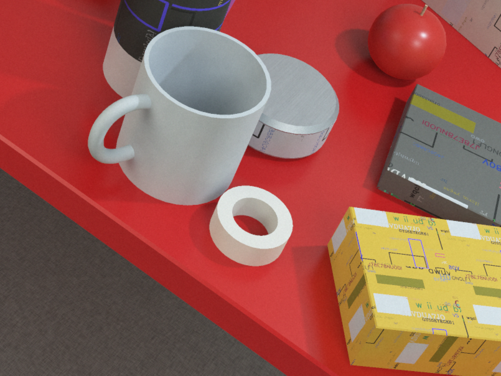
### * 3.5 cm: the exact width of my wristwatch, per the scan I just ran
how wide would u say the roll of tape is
5.1 cm

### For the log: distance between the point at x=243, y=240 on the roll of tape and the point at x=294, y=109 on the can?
12.3 cm

